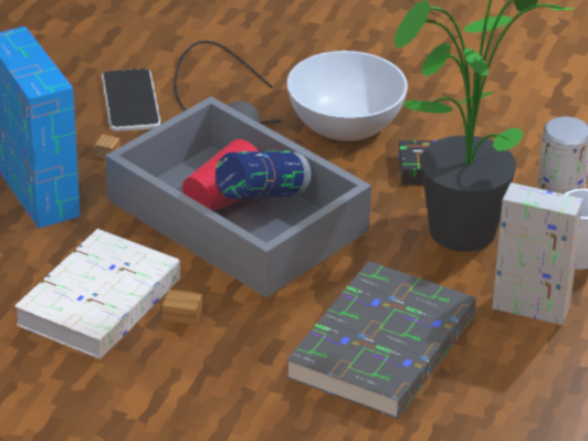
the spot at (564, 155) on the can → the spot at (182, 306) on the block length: 0.6 m.
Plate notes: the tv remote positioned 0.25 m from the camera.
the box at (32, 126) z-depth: 2.8 m.
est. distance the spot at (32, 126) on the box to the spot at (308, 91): 0.5 m.
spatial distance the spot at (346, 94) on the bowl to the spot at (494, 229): 0.4 m.
